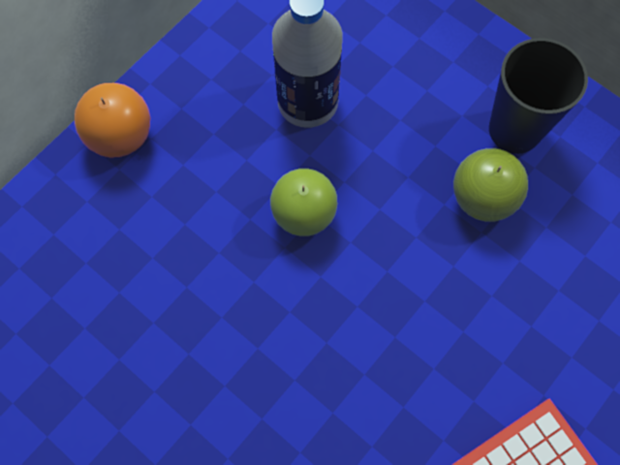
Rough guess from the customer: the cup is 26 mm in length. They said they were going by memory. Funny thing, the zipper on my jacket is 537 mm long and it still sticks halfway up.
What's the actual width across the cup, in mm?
about 77 mm
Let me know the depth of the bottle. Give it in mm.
about 725 mm
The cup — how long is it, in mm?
about 121 mm
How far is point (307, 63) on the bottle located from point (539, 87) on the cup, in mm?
about 256 mm
